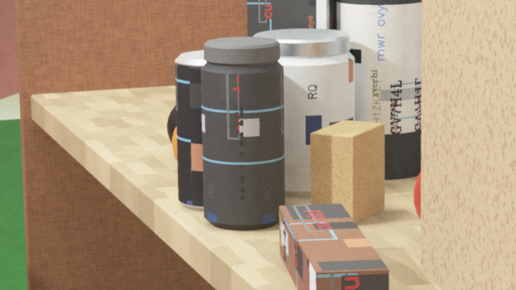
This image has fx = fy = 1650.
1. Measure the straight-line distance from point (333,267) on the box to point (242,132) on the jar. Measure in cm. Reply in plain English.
~24.5cm
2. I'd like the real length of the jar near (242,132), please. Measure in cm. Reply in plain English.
My estimate is 14.5cm.
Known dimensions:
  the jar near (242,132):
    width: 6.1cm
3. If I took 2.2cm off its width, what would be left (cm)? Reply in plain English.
That would be 3.9cm.
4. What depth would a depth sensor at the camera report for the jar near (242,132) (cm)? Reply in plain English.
122.3cm from the camera.
